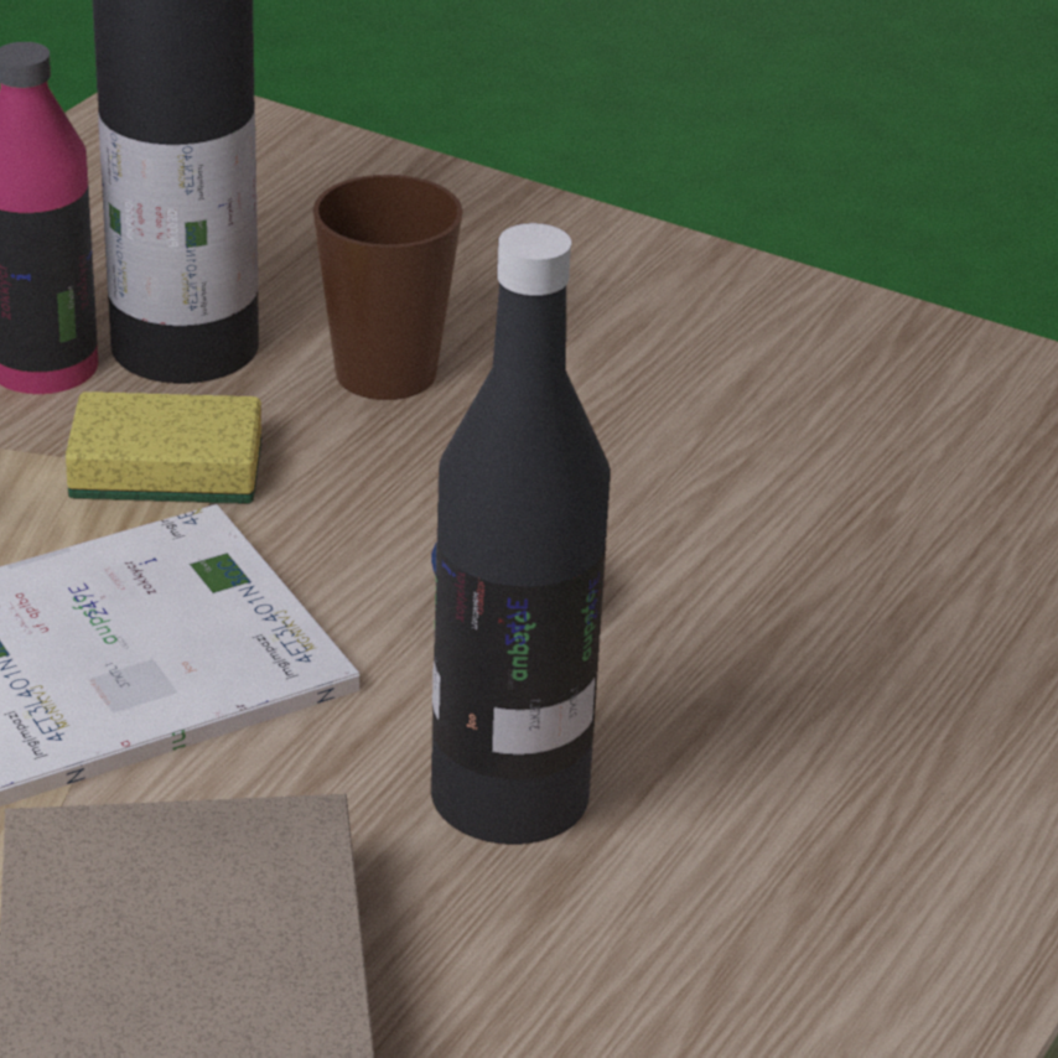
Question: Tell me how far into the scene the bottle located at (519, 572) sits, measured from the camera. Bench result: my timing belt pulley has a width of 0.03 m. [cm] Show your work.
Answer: Real span ~ 7.5 cm
Endpoints: (437, 530), (607, 538)
Span in pixels = sqrt((607 - 437)**2 + (538 - 530)**2) = 170 px
Focal length ~ 2880 px
Depth = focal length * real span / span in pixels = 2880 * 7.5 / 170 = 127.1 cm
